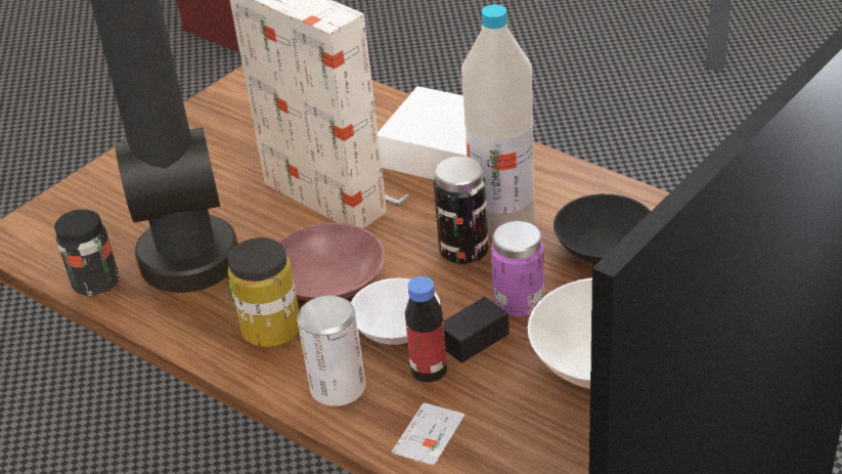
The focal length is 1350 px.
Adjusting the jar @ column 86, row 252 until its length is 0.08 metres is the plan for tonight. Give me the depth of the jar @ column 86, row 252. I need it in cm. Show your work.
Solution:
Actual size ≈ 11.0 cm
Edges: (73, 211), (100, 294)
Size in the image = √((100 - 73)² + (294 - 211)²) = 87 px
Depth = focal length · actual size / size in the image = 1350 · 11.0 / 87 = 170.7 cm
